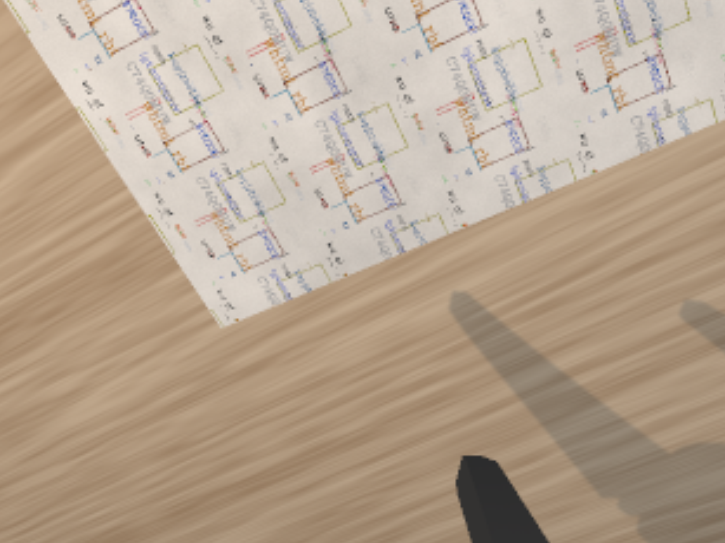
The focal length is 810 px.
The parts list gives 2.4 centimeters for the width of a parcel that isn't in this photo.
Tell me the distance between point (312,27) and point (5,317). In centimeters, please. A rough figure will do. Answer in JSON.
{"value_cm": 21}
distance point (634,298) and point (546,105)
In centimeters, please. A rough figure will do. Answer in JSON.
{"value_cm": 11}
